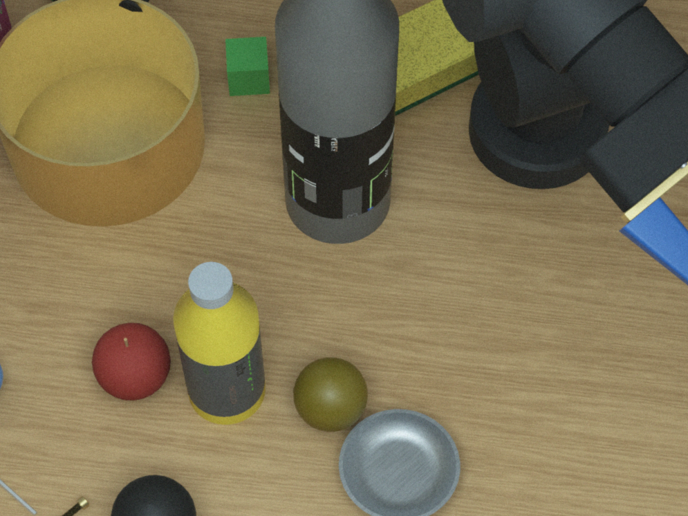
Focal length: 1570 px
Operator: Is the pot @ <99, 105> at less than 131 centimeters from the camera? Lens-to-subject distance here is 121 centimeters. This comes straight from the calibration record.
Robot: Yes
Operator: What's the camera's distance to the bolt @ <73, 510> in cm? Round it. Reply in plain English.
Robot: That's 104 centimeters.
